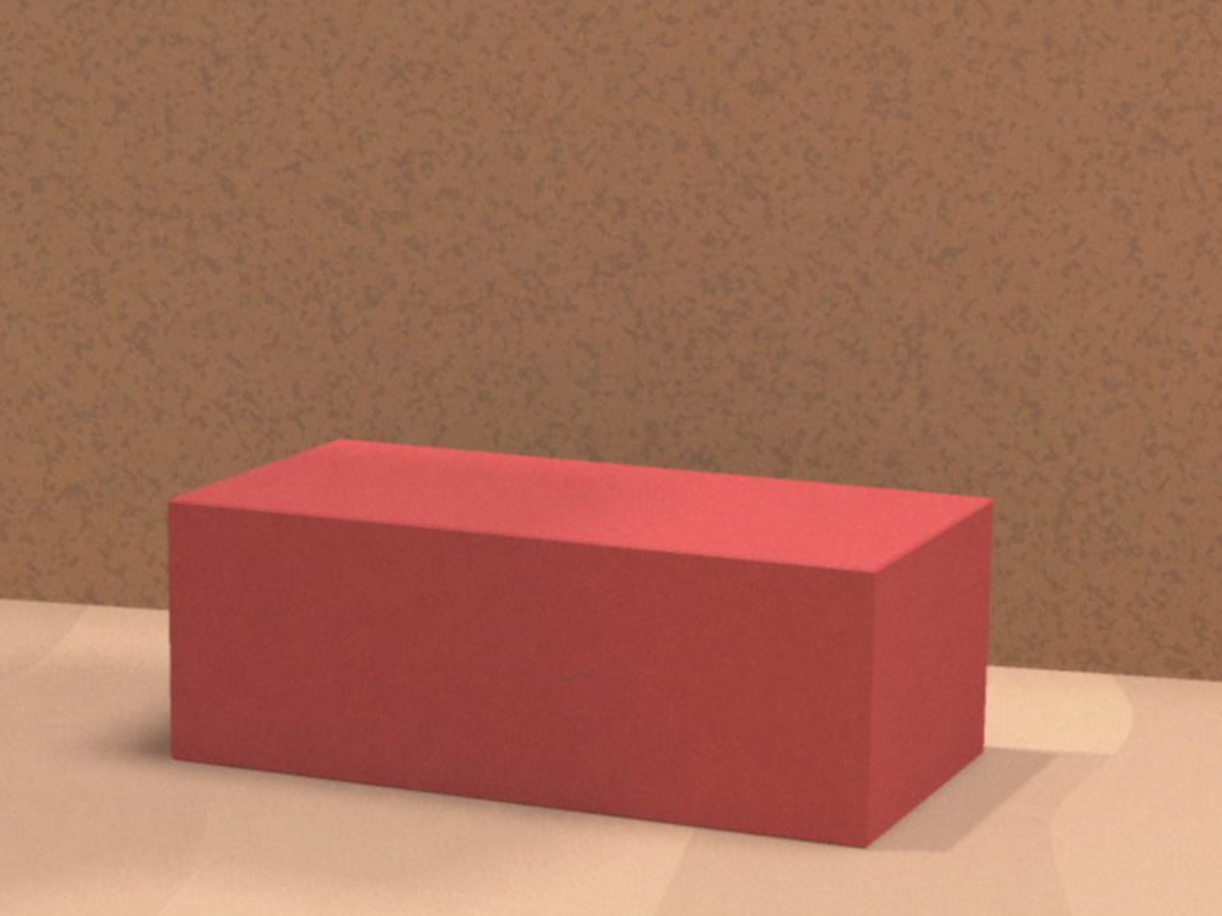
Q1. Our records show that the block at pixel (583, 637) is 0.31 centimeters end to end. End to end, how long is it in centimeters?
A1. It looks closer to 10.4 centimeters, so I'd double-check that 0.31 centimeters.

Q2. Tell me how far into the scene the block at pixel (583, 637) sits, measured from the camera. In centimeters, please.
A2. 43.5 centimeters.

